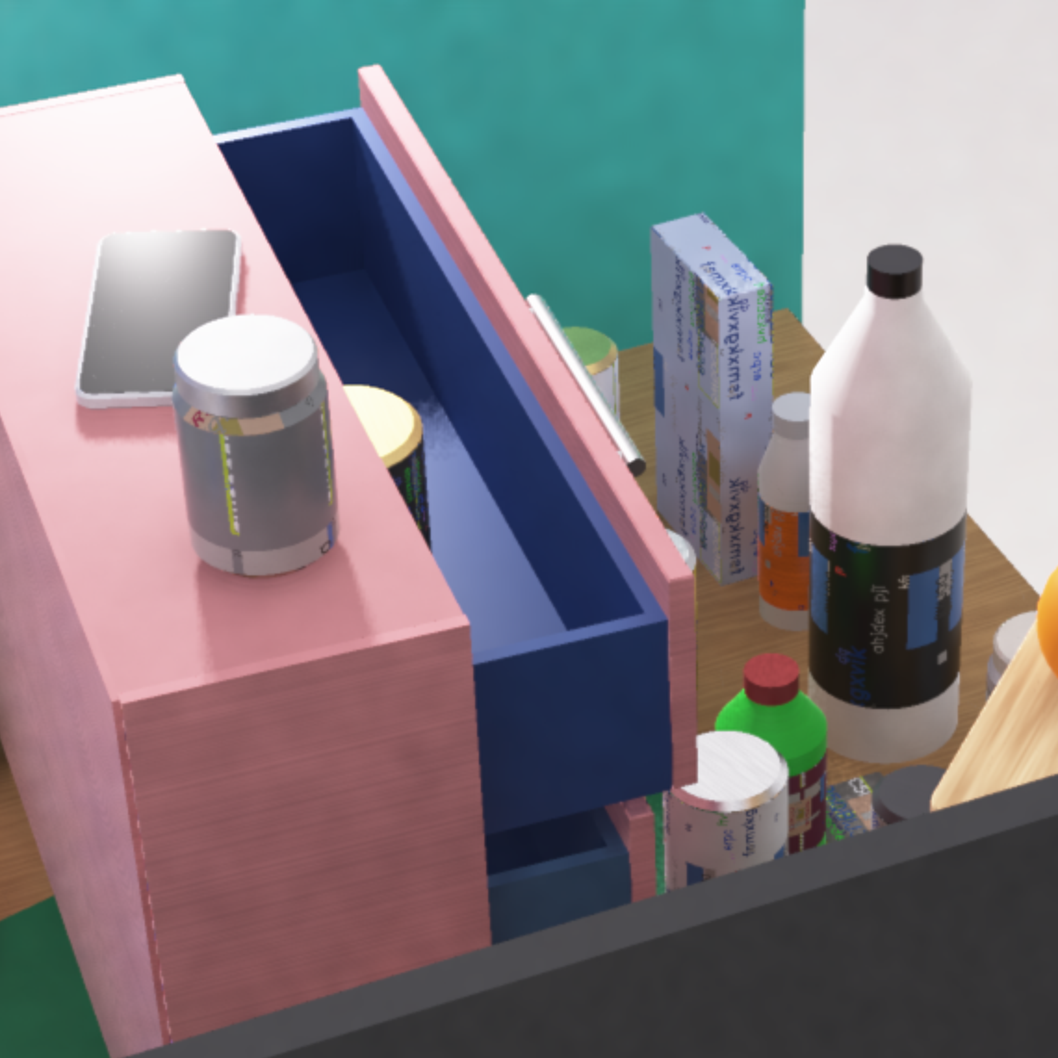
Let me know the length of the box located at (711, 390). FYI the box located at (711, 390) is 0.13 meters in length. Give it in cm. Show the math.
Actual span ~ 13.0 cm (your figure)
There's nothing to calculate: the length is 13.0 cm.
